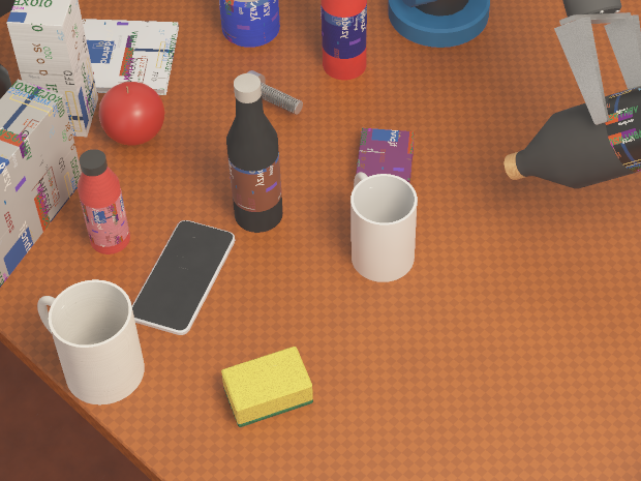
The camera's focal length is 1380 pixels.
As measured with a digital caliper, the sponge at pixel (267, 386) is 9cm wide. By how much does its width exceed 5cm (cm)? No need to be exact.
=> 4cm
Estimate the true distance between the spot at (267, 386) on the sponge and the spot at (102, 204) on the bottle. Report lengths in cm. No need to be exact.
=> 30cm
